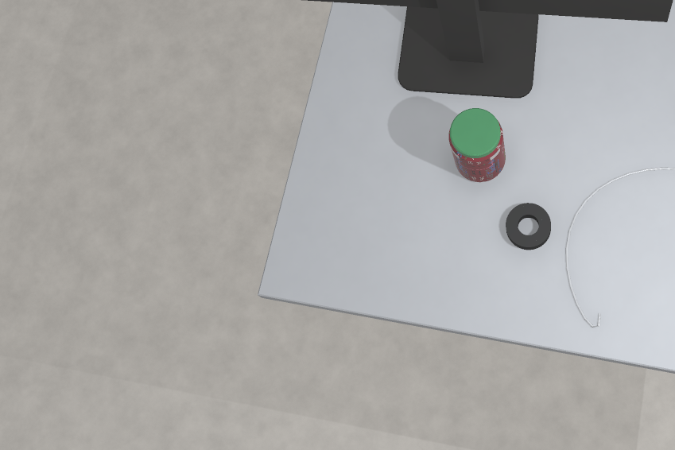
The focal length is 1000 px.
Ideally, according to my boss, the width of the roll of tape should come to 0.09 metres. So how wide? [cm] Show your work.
Depth ≈ 150.5 cm
Endpoints: (506, 226), (550, 226)
Apparent span = 550 − 506 = 44 px
Physical span = depth × apparent span ÷ focal length = 150.5 × 44 ÷ 1000 = 6.6 cm
